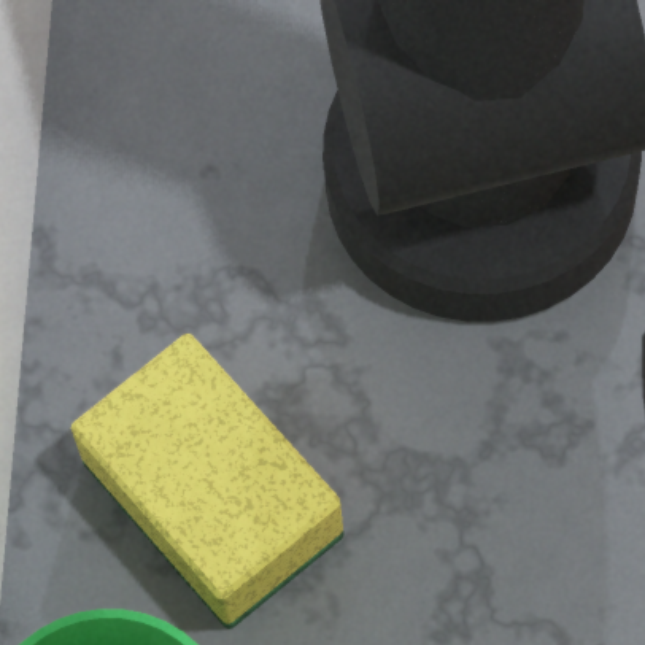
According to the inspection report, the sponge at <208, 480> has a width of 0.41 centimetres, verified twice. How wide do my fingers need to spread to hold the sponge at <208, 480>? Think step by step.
0.41 centimetres can't be right, so I'll go by the picture.
Distance ≈ 104.8 cm
Endpoints: (144, 535), (271, 425)
Apparent size = √((271 - 144)² + (535 - 425)²) = 168 px
Focal length ≈ 2980 px
True size = distance × apparent size / focal length = 104.8 × 168 / 2980 = 5.9 cm
